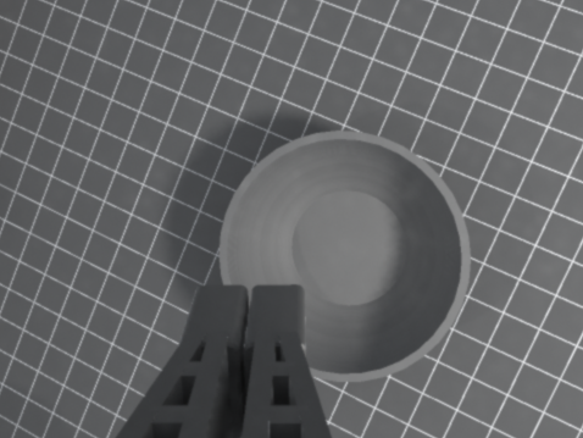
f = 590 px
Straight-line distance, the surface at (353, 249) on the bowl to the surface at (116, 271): 11 cm.
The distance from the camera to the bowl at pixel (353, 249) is 24 cm.
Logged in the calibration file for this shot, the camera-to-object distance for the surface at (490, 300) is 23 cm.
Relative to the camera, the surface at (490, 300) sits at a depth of 23 cm.
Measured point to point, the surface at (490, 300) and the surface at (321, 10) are 13 cm apart.
